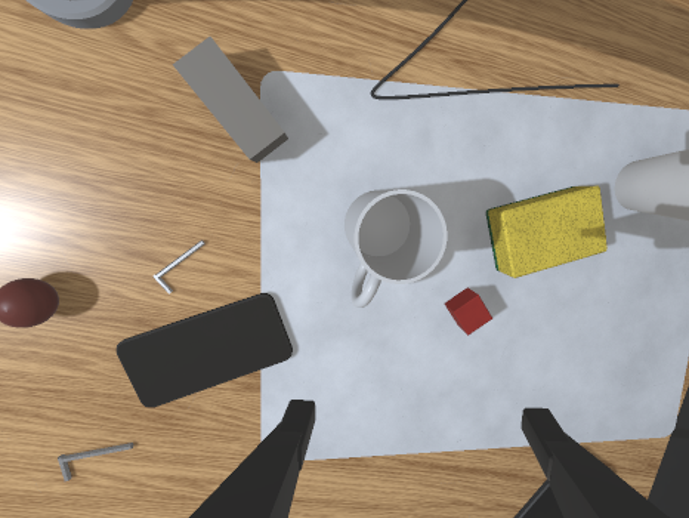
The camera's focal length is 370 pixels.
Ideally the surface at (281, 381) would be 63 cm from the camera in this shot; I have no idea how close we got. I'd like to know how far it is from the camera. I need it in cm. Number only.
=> 39.6
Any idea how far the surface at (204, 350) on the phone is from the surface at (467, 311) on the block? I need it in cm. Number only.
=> 26.4
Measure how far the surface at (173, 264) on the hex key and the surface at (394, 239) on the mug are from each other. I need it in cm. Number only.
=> 21.3
